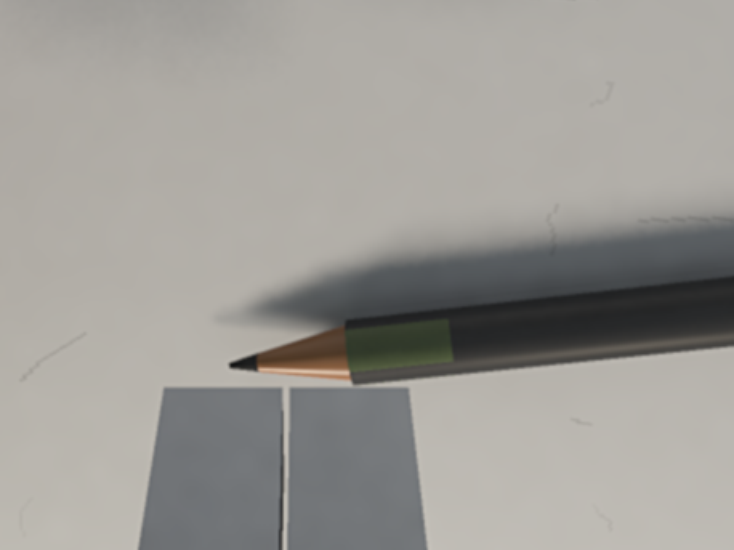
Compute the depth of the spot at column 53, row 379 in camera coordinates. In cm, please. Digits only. 15
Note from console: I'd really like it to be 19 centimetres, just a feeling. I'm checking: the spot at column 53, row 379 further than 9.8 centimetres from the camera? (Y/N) Y
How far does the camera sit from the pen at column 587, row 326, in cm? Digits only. 13.3
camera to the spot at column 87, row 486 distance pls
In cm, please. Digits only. 16.4
